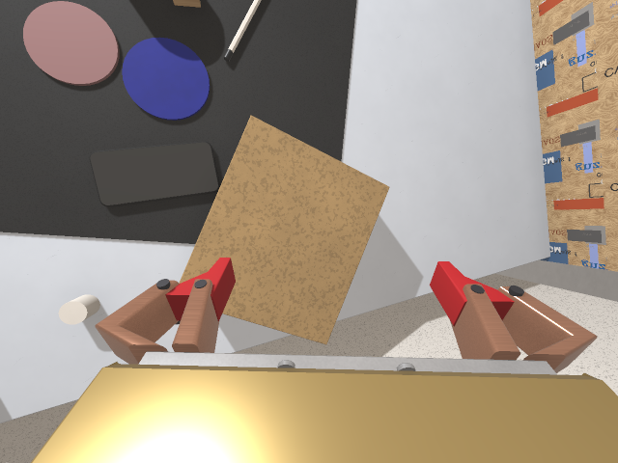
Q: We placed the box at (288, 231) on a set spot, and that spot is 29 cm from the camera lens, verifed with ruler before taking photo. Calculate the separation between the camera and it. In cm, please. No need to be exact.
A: 29 cm.
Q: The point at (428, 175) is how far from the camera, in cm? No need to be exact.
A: 42 cm.
